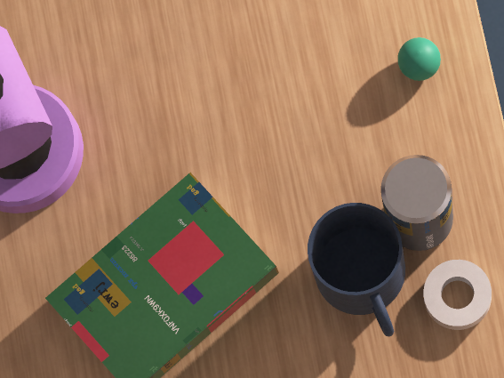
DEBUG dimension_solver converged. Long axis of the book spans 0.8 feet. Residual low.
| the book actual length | 0.8 feet |
